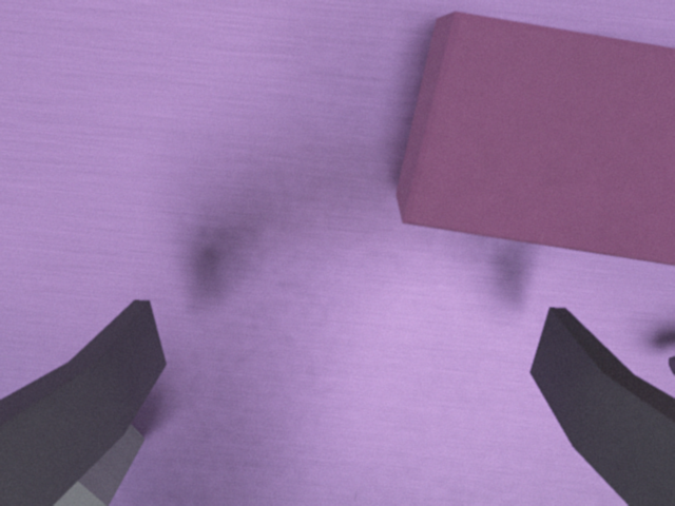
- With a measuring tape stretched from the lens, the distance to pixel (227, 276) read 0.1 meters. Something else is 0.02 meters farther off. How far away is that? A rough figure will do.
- 0.12 meters
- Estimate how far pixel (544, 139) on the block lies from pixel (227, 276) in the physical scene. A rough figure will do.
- roughly 0.08 meters
